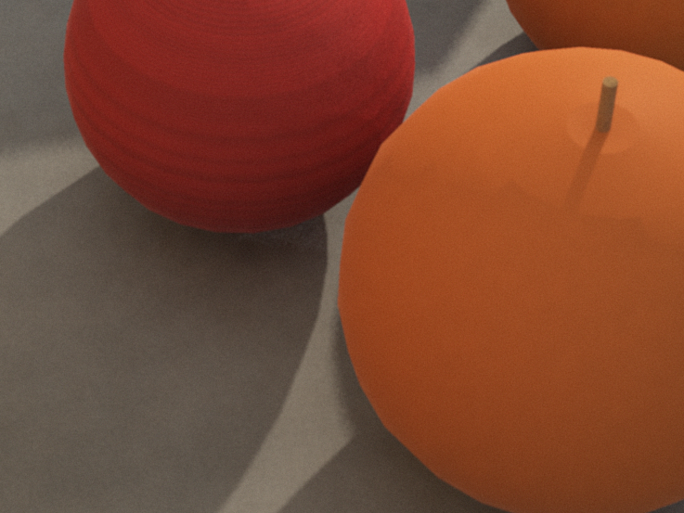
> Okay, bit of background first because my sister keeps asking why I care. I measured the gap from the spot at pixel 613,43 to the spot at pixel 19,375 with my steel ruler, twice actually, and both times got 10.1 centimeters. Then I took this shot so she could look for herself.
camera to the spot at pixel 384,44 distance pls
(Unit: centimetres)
34.6
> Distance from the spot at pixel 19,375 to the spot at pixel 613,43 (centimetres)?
10.1
